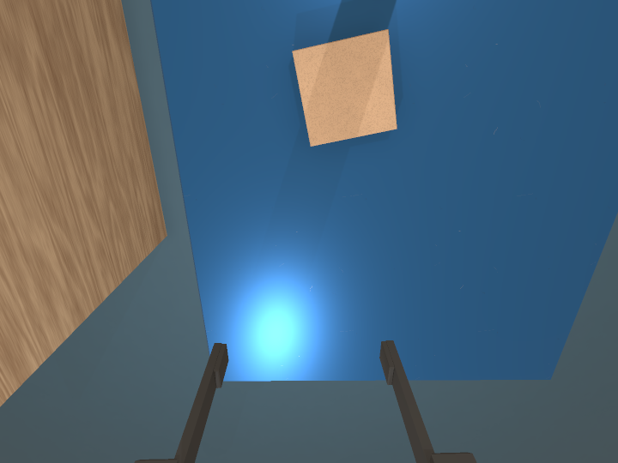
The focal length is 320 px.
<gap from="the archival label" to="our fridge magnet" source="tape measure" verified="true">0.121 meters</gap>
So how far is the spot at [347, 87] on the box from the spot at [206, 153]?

0.174 meters

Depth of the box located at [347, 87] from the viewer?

0.327 meters

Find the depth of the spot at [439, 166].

0.383 meters

